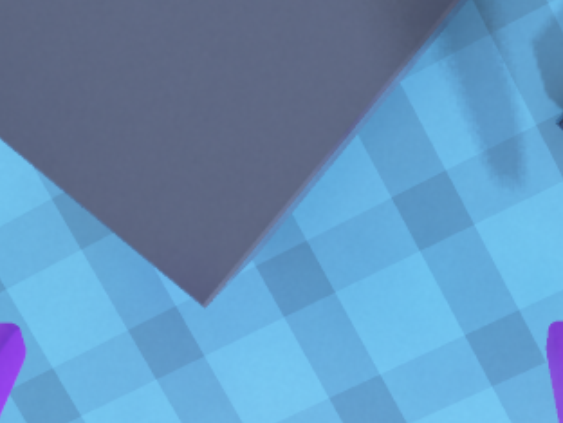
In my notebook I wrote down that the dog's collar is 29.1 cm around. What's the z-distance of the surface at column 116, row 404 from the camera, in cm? 16 centimeters
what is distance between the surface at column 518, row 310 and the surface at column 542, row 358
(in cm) 1 centimeter
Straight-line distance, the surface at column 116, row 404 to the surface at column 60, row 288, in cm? 2.4 centimeters
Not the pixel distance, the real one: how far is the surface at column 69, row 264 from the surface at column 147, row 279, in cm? 1.4 centimeters
